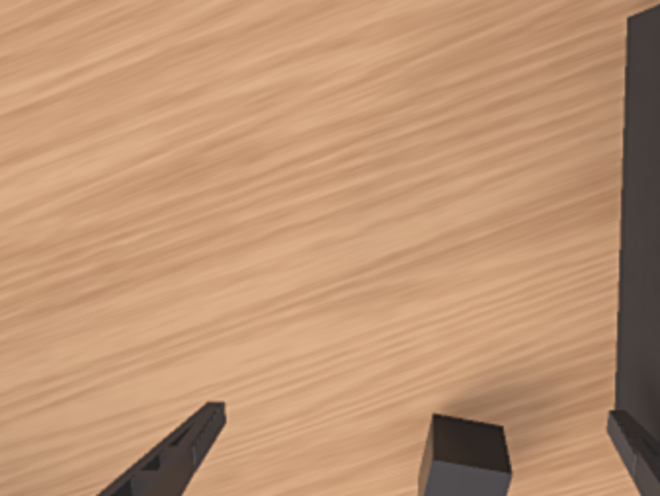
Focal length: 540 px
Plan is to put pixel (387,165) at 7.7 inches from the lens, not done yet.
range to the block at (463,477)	6 inches
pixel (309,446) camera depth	7.4 inches
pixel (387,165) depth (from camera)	6.2 inches
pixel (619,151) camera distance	5.6 inches
